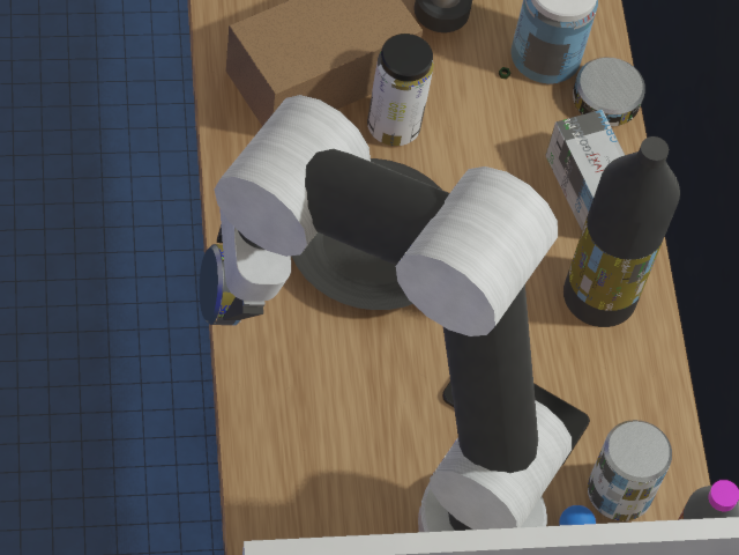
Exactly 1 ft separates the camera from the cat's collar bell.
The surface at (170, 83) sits 12.6 ft from the camera.
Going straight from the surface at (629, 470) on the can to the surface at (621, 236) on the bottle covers 0.8 ft.
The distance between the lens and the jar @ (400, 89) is 8.5 ft.
